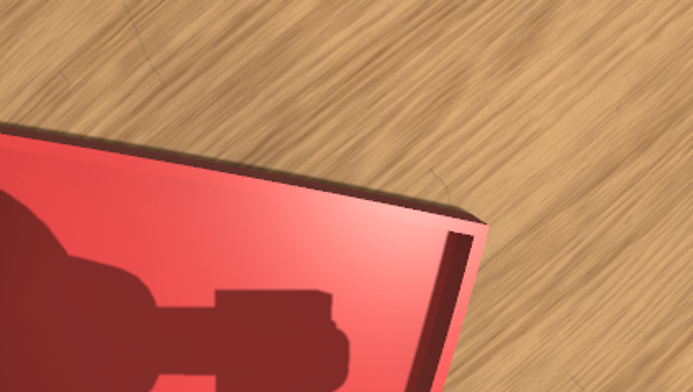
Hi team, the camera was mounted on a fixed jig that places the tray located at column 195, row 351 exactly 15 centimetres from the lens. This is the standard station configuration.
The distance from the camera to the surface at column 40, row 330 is 14.4 centimetres.
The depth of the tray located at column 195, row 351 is 15 centimetres.
